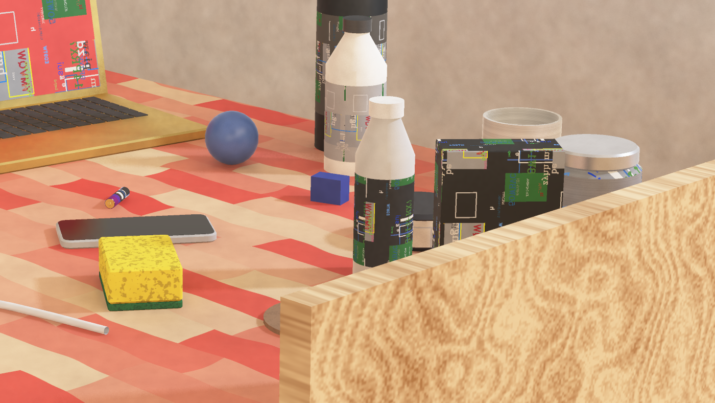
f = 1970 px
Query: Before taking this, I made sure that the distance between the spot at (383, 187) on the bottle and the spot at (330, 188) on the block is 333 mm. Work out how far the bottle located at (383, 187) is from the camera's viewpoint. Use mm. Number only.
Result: 2116
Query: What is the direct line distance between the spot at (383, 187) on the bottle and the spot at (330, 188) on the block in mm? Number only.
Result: 333
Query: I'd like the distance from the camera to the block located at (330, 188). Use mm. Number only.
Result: 2443
